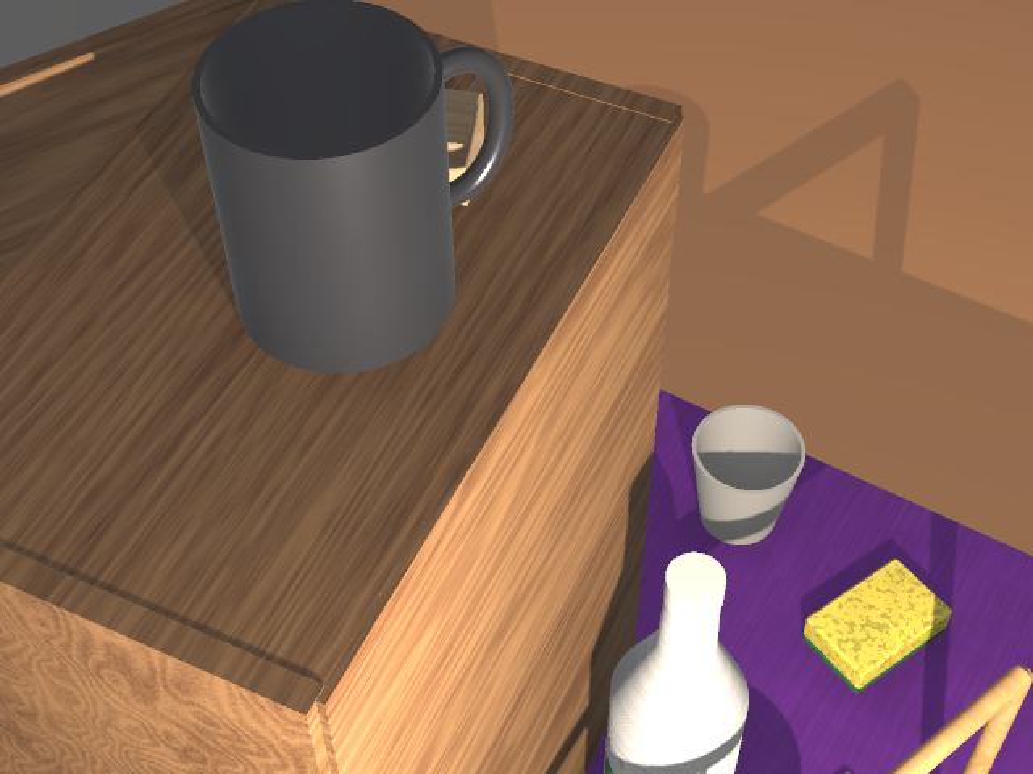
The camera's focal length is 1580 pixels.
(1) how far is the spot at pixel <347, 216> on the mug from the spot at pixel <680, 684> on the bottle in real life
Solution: 0.378 meters
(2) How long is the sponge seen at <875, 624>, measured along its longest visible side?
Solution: 0.089 meters
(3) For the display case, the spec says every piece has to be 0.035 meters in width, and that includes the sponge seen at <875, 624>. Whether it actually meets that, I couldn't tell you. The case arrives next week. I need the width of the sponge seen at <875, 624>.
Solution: 0.059 meters
